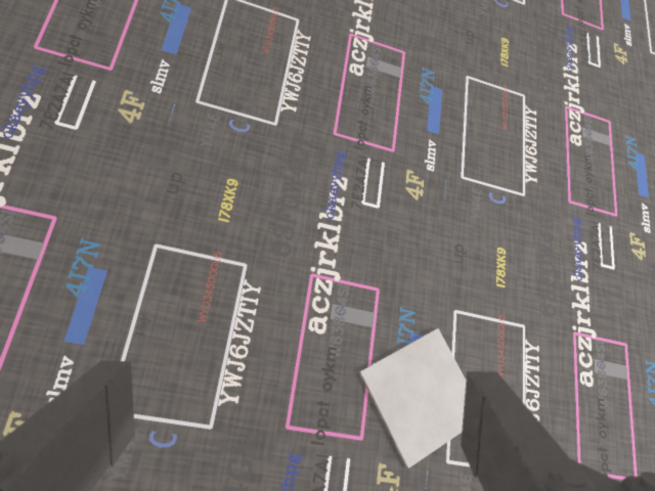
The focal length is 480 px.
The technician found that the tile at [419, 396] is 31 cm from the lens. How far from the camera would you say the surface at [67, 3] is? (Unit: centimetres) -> 33 cm
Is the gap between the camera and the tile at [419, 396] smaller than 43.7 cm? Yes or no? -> yes
